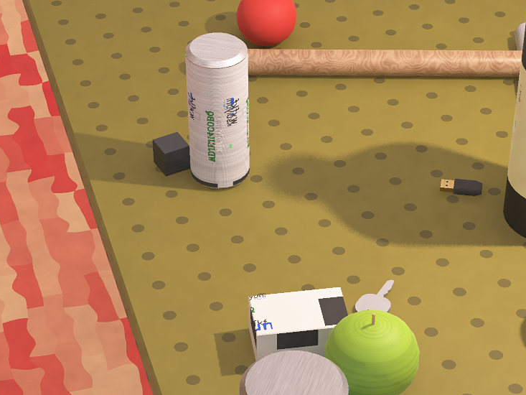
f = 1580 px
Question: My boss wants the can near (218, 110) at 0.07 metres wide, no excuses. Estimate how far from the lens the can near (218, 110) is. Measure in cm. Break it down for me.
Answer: Real size ≈ 5.1 cm
Endpoints: (188, 112), (247, 109)
Size in pixels = √((247 − 188)² + (112 − 109)²) = 59 px
Depth = focal length × real size ÷ size in pixels = 1580 × 5.1 ÷ 59 = 136.6 cm
